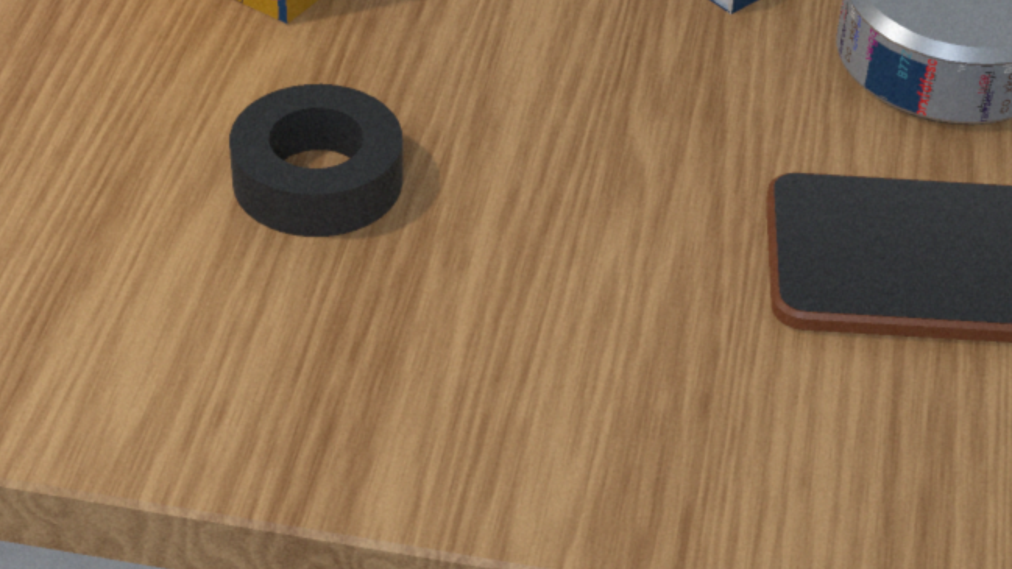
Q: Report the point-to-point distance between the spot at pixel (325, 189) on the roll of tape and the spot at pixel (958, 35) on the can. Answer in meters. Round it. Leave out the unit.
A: 0.23
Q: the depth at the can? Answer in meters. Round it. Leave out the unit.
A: 0.76
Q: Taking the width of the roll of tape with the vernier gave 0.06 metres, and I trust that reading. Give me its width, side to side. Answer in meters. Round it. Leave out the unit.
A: 0.06
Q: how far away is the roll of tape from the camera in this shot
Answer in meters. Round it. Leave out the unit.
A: 0.75
